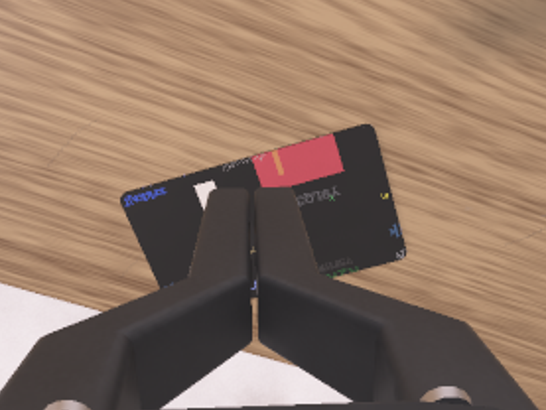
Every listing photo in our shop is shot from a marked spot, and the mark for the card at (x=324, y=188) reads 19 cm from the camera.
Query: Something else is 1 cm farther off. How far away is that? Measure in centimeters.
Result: 20 cm
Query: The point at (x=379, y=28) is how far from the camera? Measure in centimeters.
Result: 16.6 cm
